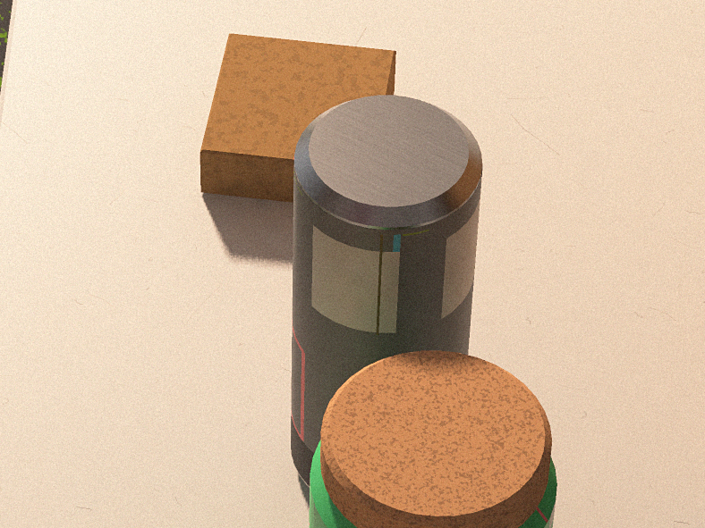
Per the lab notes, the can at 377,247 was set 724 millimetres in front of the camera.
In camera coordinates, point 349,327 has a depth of 748 millimetres.
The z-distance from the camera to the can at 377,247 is 724 millimetres.
